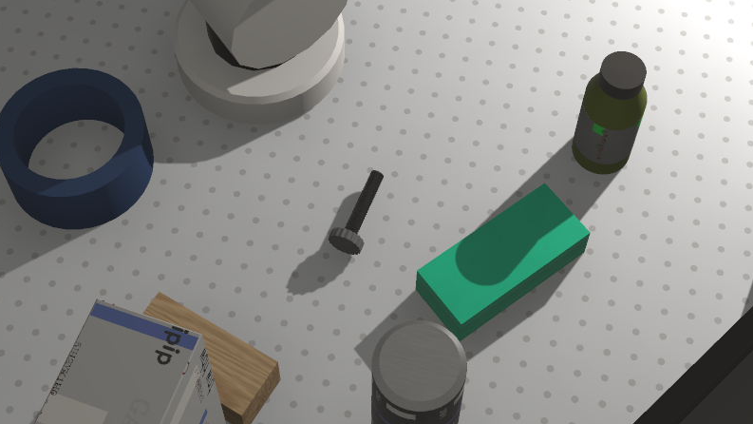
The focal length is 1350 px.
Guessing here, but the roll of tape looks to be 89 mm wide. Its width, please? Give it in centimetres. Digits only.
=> 10
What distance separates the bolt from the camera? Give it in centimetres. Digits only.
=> 91
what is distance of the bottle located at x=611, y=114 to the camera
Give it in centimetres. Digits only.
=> 90
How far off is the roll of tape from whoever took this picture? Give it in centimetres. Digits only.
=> 96.4
